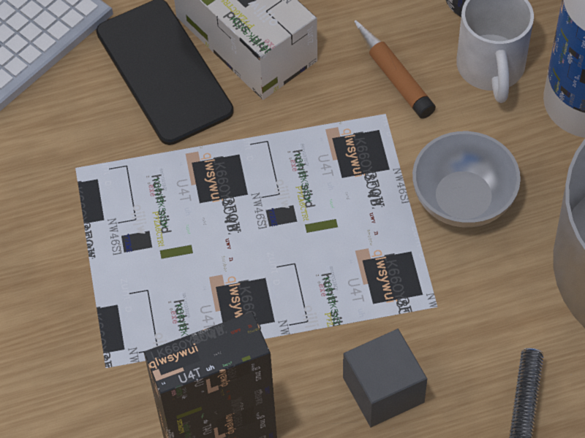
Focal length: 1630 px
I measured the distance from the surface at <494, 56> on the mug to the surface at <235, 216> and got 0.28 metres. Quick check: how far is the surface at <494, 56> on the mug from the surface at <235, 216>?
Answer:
0.28 metres
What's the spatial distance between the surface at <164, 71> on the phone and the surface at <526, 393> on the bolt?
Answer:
0.47 metres
